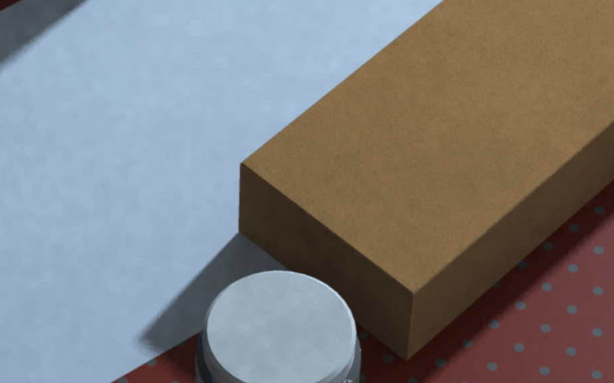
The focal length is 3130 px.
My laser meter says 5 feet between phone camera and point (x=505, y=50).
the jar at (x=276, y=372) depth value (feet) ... 4
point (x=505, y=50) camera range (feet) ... 5
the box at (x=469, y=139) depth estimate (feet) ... 5
